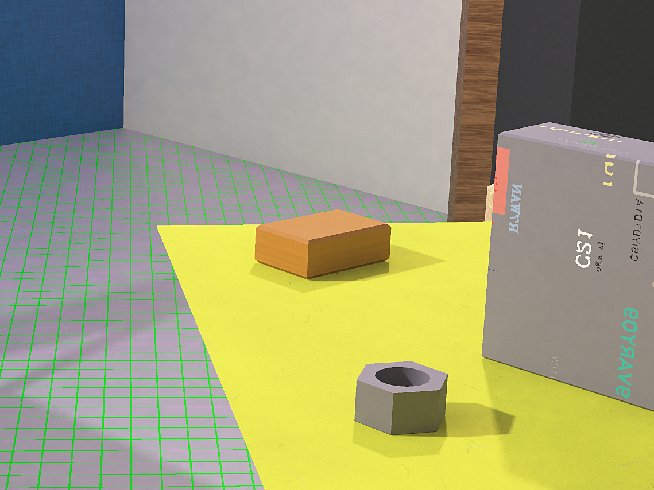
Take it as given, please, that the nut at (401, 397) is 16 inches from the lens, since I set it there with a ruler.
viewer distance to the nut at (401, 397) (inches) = 16
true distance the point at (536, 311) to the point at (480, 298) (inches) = 3
